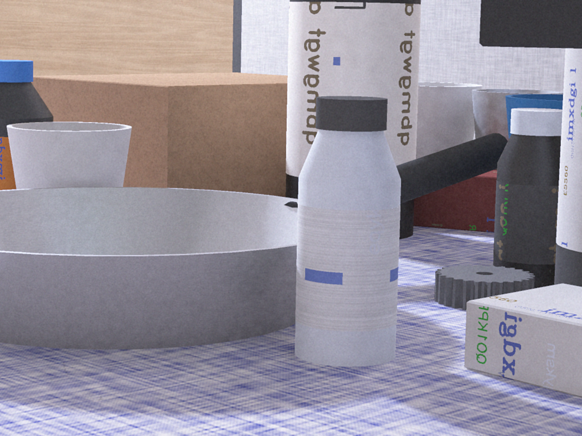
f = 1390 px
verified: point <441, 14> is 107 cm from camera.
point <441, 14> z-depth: 107 cm.
